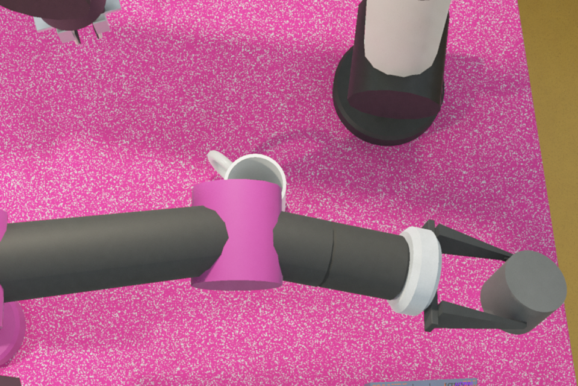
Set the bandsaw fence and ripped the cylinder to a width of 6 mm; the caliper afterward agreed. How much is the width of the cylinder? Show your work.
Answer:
6 mm can't be right, so I'll go by the picture.
Depth ≈ 85.3 cm
Edge pixels: (499, 315), (555, 263)
Size in pixels = √((555 - 499)² + (315 - 263)²) = 76 px
Focal length ≈ 1030 px
Real size = depth × size in pixels / focal length = 85.3 × 76 / 1030 = 6.3 cm
